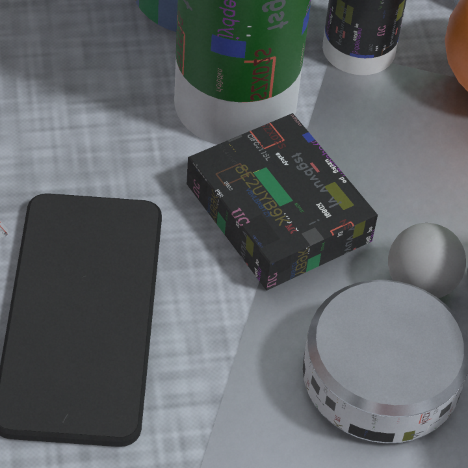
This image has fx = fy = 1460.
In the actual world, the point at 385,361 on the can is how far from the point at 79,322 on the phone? 166 millimetres
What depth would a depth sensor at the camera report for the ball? 786 millimetres
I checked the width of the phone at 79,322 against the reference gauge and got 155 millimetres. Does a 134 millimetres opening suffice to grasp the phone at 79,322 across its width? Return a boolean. false
